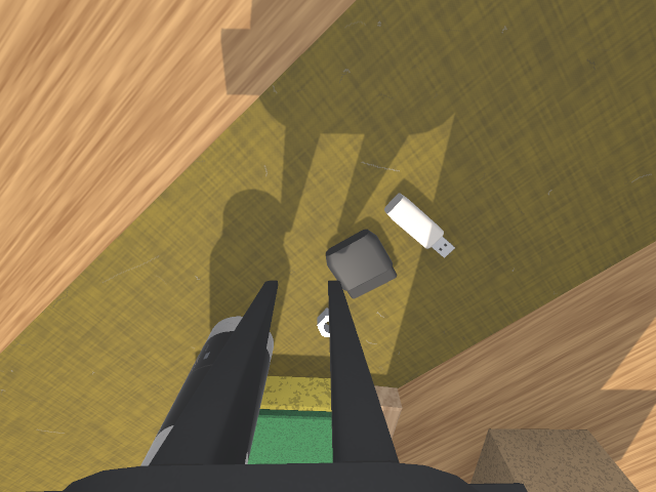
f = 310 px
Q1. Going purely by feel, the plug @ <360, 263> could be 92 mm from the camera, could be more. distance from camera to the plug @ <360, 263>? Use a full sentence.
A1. The range from the camera to the plug @ <360, 263> is 173 mm.

